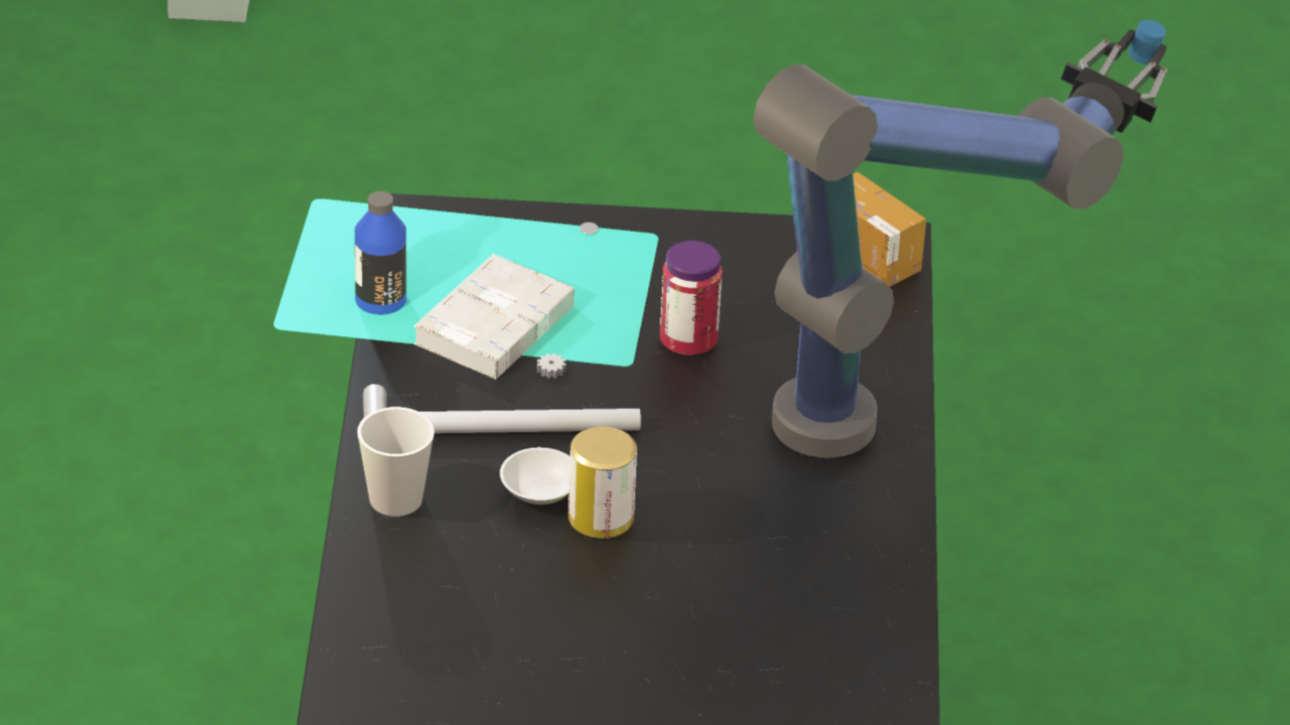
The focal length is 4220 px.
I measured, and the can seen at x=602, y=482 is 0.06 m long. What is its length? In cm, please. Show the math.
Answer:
Physical size = 6.0 cm, as given
So the length is 6.0 cm.
